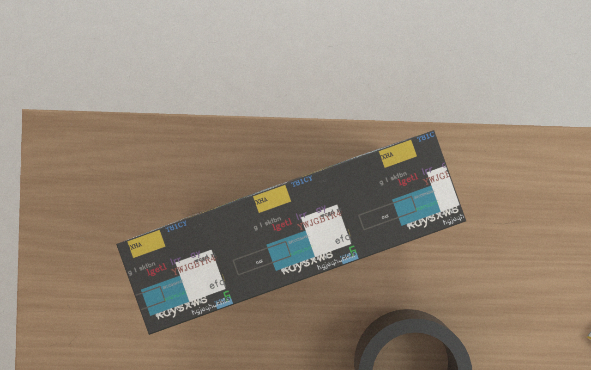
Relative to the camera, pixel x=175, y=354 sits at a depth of 722 millimetres.
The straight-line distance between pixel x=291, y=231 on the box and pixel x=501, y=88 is 1080 millimetres.
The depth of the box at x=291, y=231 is 449 millimetres.
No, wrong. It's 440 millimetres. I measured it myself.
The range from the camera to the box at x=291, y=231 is 440 millimetres.
